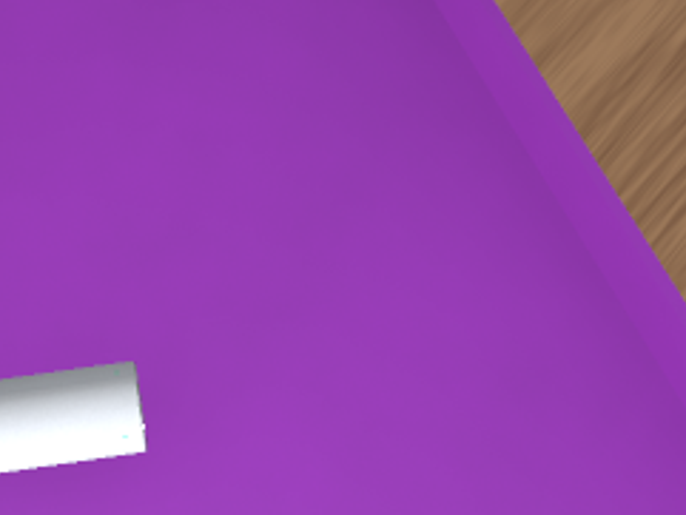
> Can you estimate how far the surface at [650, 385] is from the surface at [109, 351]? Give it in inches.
5.3
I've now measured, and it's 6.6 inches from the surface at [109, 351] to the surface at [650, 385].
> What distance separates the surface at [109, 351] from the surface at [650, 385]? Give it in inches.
6.6
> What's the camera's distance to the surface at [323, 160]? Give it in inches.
11.7
